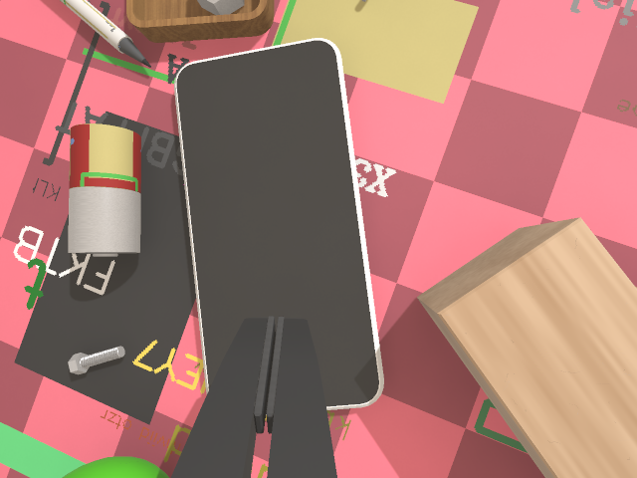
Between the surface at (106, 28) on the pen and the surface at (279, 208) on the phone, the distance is 11.2 cm.
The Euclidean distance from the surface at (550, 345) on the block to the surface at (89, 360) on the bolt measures 17.4 cm.
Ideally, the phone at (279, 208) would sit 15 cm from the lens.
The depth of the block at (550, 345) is 10.6 cm.
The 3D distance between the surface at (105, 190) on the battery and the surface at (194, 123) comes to 4.4 cm.
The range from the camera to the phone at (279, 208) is 15.4 cm.
